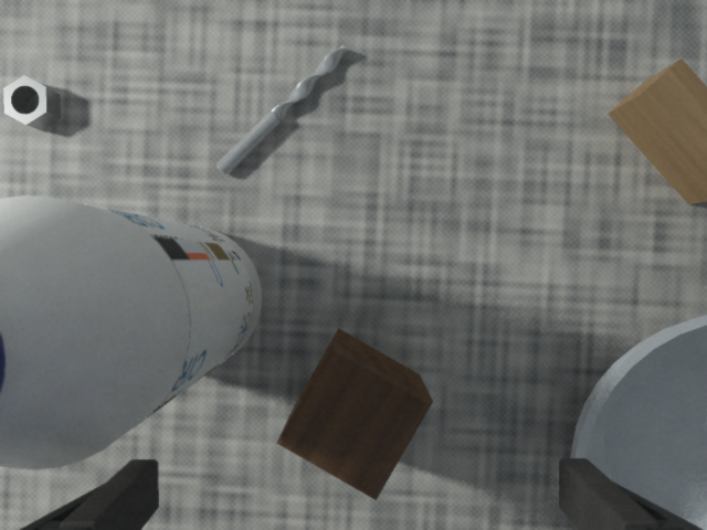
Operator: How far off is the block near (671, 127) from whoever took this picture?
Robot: 0.157 metres
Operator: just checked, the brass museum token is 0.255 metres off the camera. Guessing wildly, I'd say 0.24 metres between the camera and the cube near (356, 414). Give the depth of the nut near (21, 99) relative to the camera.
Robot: 0.179 metres
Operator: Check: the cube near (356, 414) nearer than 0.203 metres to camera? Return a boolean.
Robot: true
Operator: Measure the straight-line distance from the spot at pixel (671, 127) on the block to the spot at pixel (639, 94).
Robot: 0.015 metres
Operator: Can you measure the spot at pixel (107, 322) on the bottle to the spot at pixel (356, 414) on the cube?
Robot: 0.085 metres
